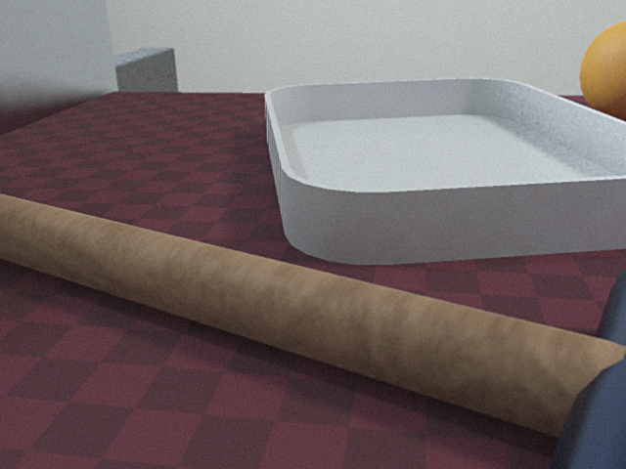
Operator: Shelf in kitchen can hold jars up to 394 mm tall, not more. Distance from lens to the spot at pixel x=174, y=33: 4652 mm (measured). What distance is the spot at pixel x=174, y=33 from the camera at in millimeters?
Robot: 4652 mm.
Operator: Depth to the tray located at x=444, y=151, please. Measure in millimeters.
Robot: 474 mm.
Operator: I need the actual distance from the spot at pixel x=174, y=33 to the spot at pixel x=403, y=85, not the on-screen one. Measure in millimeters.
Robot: 4431 mm.
